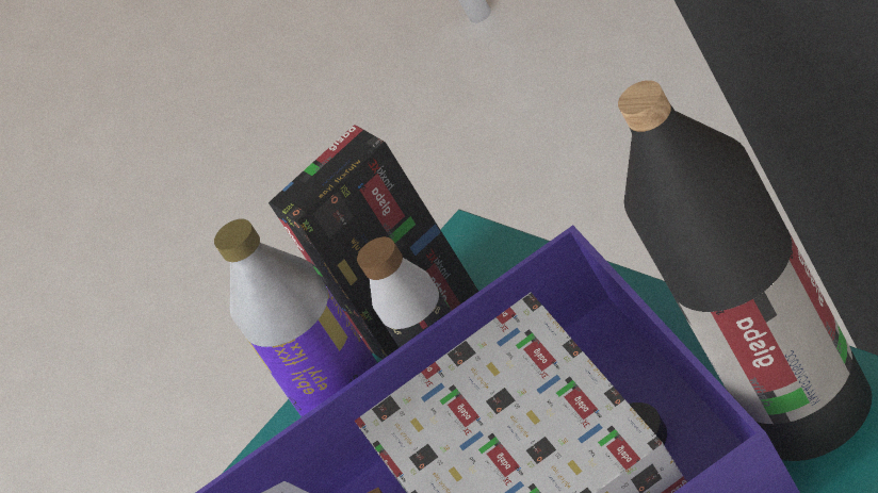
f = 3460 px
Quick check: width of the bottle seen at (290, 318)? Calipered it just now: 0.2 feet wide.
0.2 feet.

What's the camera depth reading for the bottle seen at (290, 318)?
About 7.3 feet.

